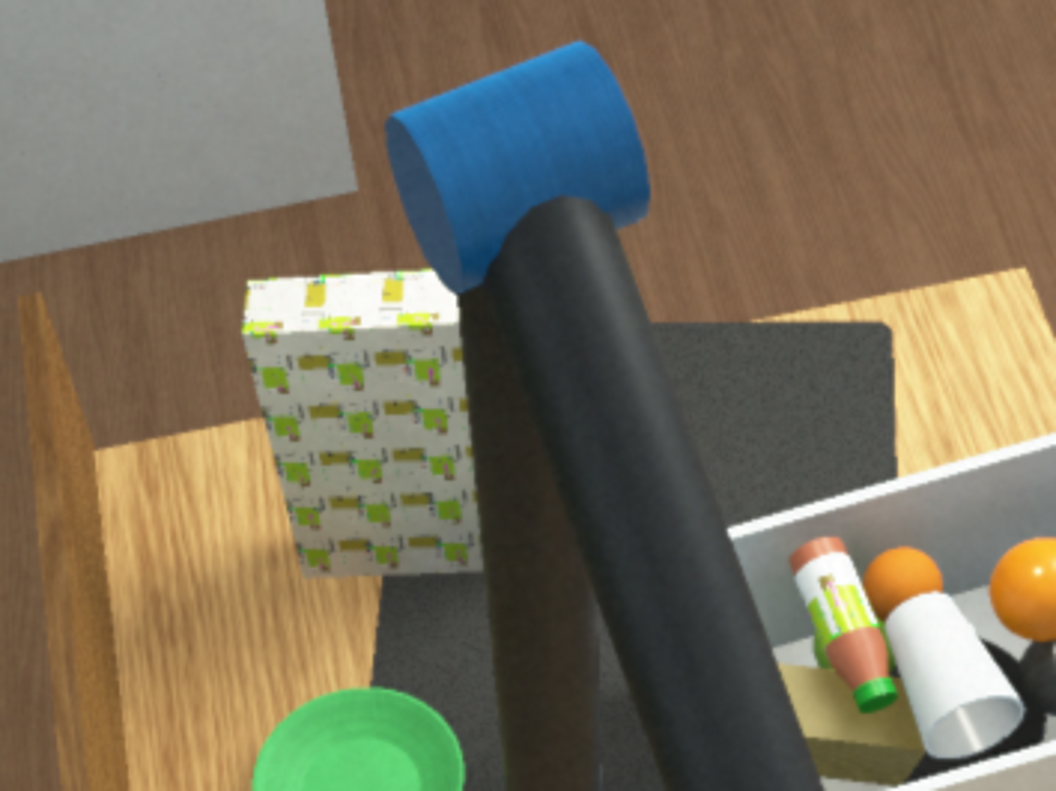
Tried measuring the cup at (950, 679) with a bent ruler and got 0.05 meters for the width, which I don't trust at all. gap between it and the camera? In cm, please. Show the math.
True span: about 6.2 cm
Opposite edges: (911, 698), (983, 650)
Span in the image = sqrt((983 - 911)^2 + (698 - 650)^2) = 87 px
Focal length: about 2400 px
Depth = focal length * true span / span in the image = 2400 * 6.2 / 87 = 171.0 cm
